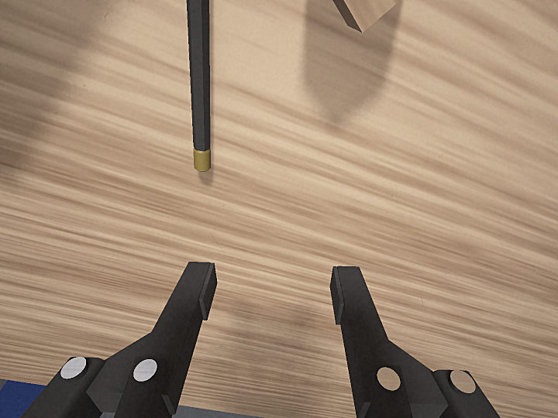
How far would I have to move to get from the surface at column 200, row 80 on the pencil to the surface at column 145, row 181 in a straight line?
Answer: 6.7 cm
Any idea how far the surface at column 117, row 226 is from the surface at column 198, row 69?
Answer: 11.2 cm
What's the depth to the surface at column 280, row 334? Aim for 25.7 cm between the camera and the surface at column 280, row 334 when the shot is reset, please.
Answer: 24.7 cm
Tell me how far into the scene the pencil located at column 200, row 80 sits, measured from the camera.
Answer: 11.5 cm
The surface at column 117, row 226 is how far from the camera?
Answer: 17.3 cm
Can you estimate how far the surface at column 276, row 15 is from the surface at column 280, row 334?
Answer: 23 cm
